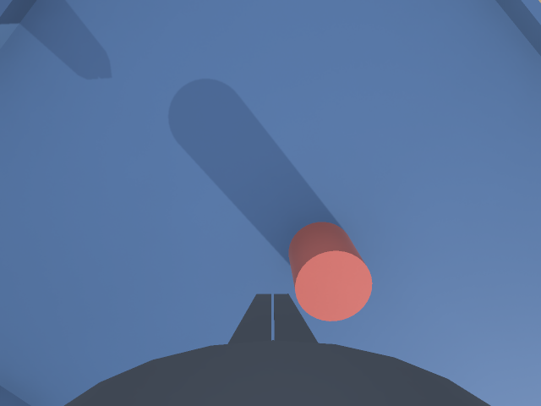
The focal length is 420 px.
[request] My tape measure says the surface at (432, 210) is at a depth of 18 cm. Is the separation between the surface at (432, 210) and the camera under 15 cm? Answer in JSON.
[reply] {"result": false}
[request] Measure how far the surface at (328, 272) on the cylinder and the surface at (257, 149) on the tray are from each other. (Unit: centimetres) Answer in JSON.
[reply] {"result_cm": 6}
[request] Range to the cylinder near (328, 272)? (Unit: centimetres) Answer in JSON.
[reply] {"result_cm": 15}
